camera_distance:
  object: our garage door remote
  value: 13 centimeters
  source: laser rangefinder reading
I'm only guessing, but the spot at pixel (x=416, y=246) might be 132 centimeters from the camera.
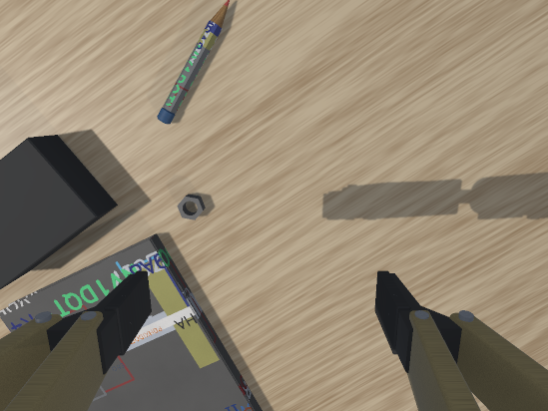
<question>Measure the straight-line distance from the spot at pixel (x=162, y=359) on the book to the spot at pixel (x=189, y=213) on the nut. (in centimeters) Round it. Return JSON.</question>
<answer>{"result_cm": 12}</answer>
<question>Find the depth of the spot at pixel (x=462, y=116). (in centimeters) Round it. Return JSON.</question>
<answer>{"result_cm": 24}</answer>
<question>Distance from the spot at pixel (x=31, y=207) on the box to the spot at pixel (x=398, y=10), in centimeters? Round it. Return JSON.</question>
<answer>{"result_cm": 27}</answer>
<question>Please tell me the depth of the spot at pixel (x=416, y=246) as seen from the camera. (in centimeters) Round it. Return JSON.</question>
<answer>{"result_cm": 27}</answer>
